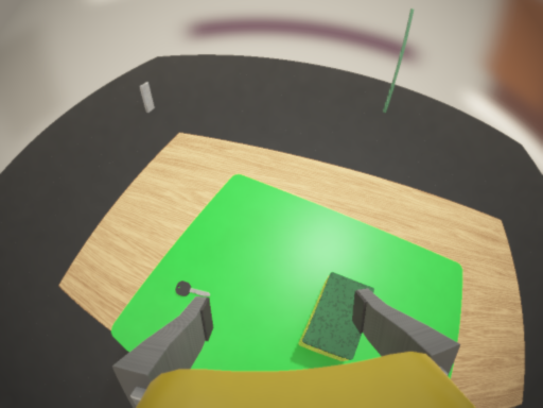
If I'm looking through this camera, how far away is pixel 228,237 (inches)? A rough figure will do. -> 16 in
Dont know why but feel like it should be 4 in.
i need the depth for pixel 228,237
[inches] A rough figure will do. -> 16 in
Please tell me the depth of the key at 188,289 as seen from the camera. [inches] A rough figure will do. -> 13 in
